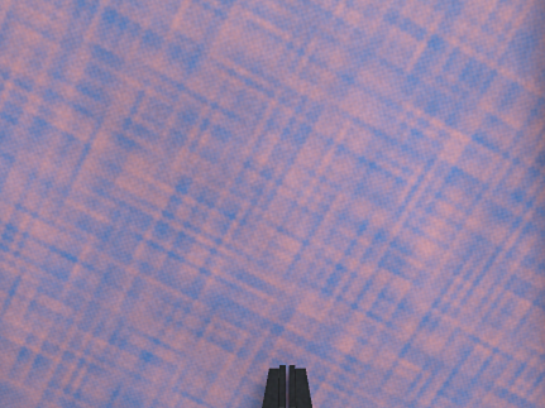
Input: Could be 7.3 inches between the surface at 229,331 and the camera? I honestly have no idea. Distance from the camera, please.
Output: 5.3 inches
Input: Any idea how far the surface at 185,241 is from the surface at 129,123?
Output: 1 inch
